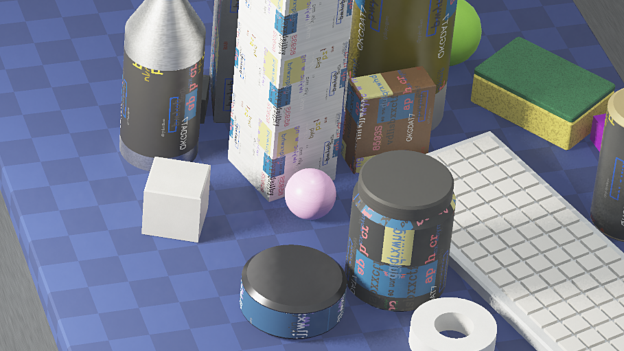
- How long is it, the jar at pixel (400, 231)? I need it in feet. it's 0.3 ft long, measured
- 0.3 ft
